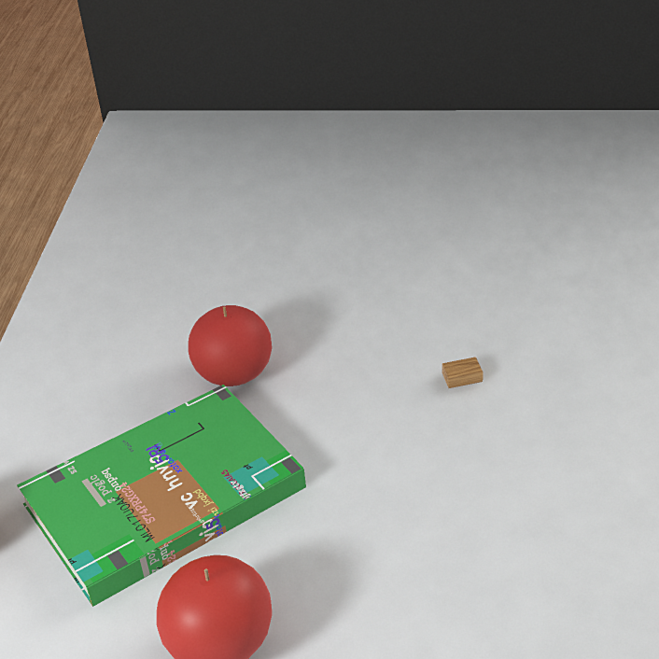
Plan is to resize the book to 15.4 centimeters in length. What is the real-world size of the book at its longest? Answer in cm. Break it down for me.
Depth: about 96.8 cm
Endpoints: (52, 547), (264, 428)
Size in the image = sqrt((264 - 52)^2 + (547 - 428)^2) = 243 px
Focal length: about 1160 px
Actual size = depth * size in the image / focal length = 96.8 * 243 / 1160 = 20.3 cm
